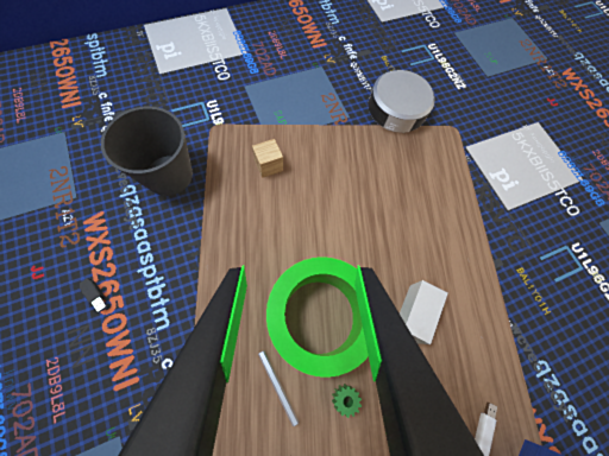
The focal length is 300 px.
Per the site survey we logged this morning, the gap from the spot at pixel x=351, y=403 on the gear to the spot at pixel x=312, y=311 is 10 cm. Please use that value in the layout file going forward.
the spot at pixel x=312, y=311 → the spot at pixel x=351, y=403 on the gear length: 10 cm.
